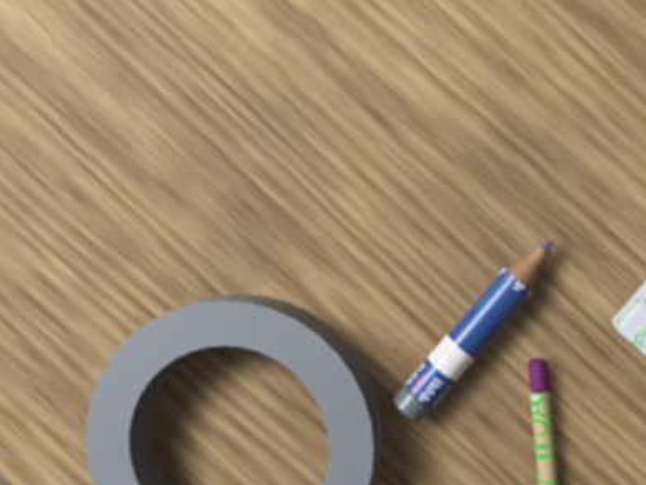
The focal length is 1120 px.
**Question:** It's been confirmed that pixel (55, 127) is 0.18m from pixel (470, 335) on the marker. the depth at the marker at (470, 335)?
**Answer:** About 0.412m.

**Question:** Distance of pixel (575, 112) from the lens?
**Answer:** About 0.413m.

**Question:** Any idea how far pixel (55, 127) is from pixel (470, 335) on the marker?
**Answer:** 0.18m.

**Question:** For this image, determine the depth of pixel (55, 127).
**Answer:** About 0.451m.

